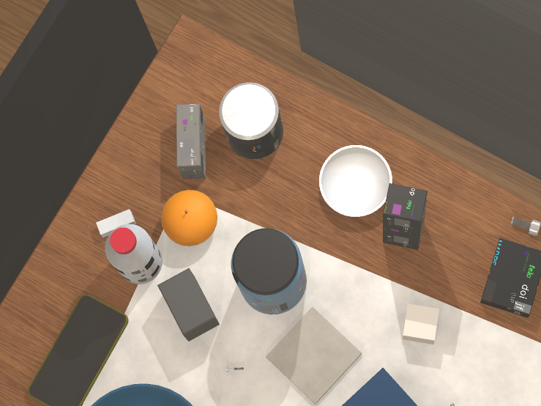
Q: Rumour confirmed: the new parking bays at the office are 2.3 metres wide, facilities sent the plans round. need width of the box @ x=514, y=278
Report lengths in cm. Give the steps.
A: Depth: about 209.6 cm
Opposite edges: (489, 270), (537, 284)
Span in the image = sqrt((537 - 489)^2 + (284 - 270)^2) = 50 px
Focal length: about 1680 px
True span = depth * span in the image / focal length = 209.6 * 50 / 1680 = 6.2 cm
